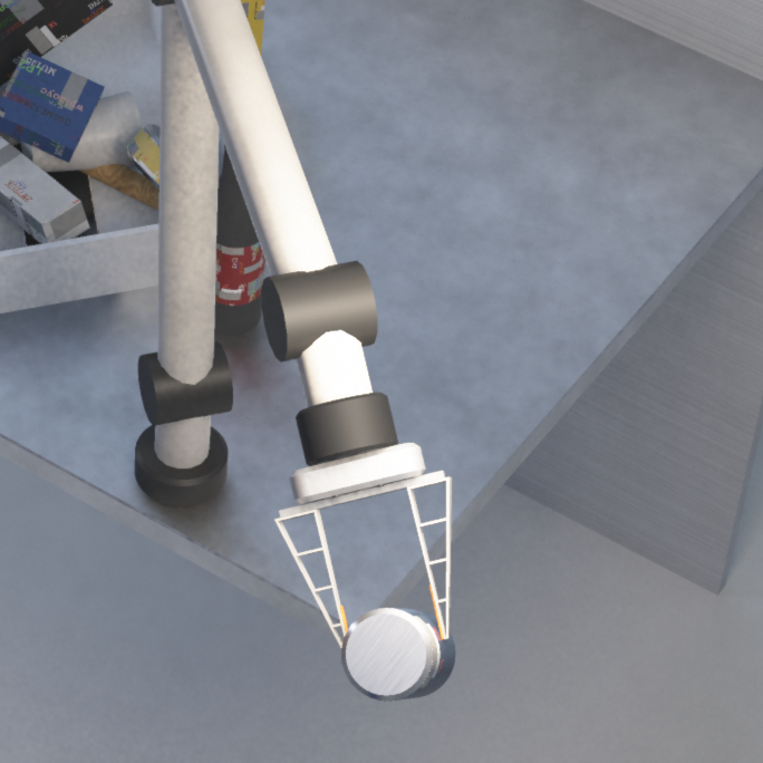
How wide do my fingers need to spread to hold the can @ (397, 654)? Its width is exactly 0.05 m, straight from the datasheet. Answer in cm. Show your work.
Real size = 5.0 cm (given)
So the width is 5.0 cm.
